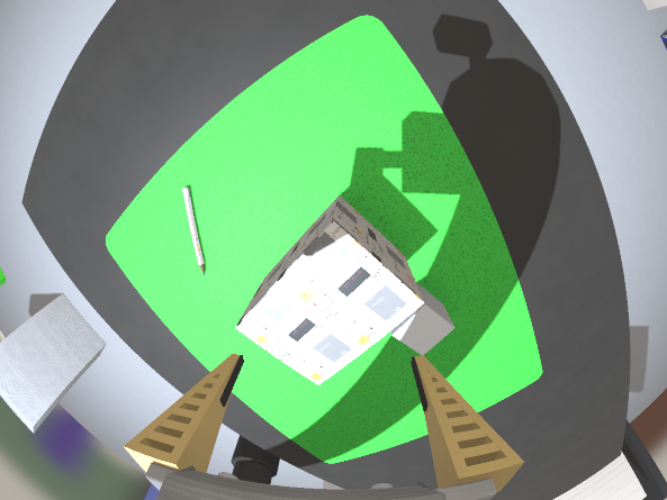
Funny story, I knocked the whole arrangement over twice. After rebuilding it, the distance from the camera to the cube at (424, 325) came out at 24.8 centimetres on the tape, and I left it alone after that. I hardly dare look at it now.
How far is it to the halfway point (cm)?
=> 12.4
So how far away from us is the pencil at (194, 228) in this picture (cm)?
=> 26.8
